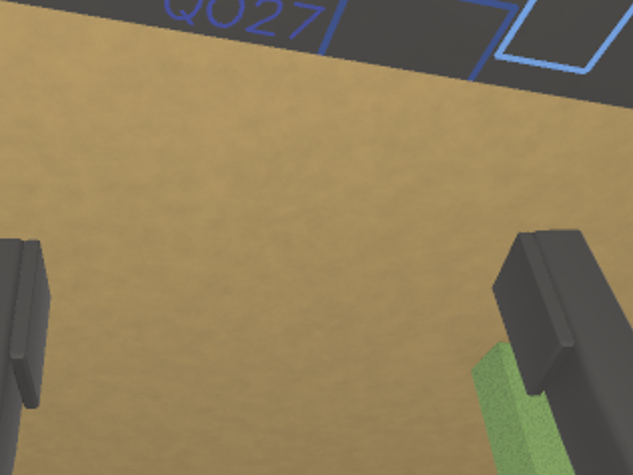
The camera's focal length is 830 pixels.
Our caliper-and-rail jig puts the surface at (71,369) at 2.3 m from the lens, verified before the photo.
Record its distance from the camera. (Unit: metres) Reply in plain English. The depth of the surface at (71,369) is 2.3 m.
